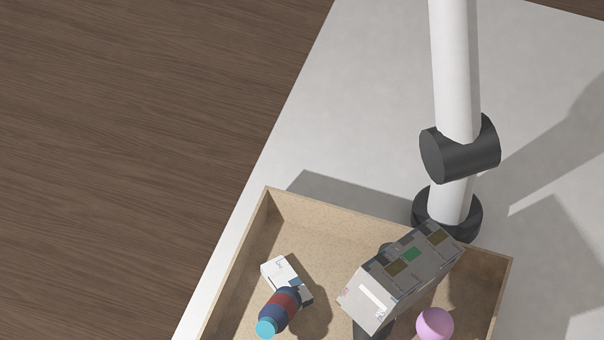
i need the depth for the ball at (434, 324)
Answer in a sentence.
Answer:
The camera is 1.91 m from the ball at (434, 324).
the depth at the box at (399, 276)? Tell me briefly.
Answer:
1.8 m from the camera.
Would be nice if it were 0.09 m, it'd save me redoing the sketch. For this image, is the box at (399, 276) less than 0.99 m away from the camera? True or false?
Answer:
false
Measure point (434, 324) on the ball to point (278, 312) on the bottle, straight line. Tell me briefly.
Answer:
Approximately 0.23 m.
